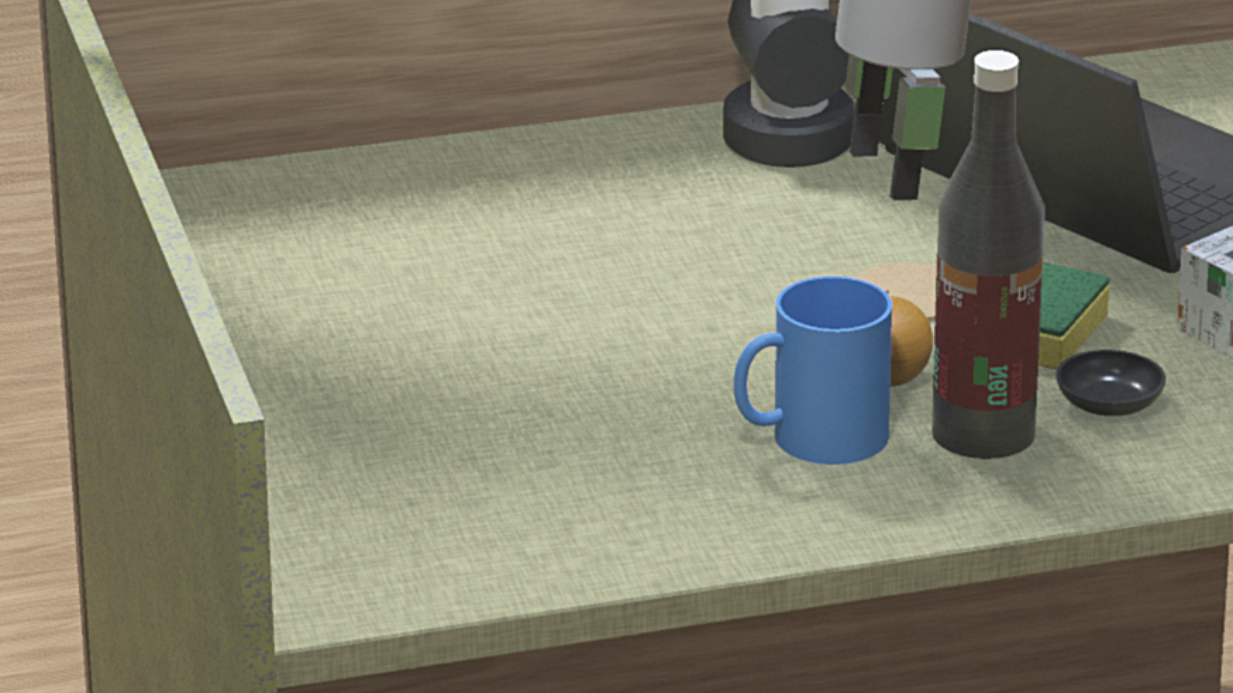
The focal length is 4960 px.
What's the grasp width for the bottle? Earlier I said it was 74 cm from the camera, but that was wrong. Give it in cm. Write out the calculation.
Depth ≈ 352.6 cm
Endpoints: (938, 253), (1042, 256)
Span in pixels = √((1042 − 938)² + (256 − 253)²) = 104 px
True span = depth × span in pixels ÷ focal length = 352.6 × 104 ÷ 4960 = 7.4 cm
